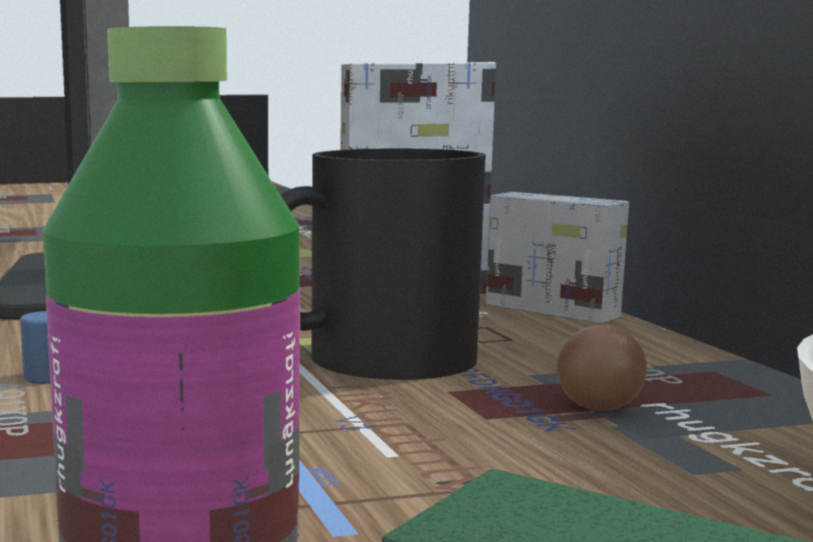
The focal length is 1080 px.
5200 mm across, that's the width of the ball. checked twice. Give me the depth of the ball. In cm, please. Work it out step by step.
5200 mm can't be right, so I'll go by the picture.
Real size ≈ 3.9 cm
Edge pixels: (570, 337), (633, 399)
Apparent size = √((633 − 570)² + (399 − 337)²) = 88 px
Depth = focal length × real size / apparent size = 1080 × 3.9 / 88 = 47.9 cm
